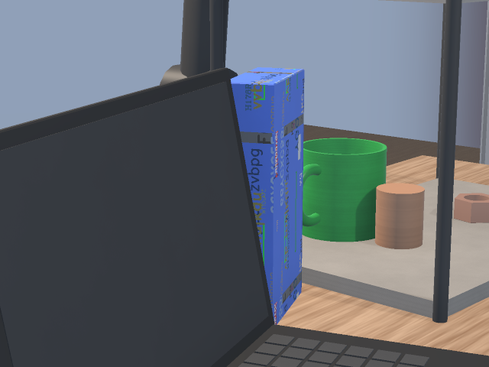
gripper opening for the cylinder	41 mm
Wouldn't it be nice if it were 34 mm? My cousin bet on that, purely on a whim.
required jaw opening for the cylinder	41 mm
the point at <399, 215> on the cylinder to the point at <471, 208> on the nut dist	122 mm
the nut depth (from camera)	1039 mm
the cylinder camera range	949 mm
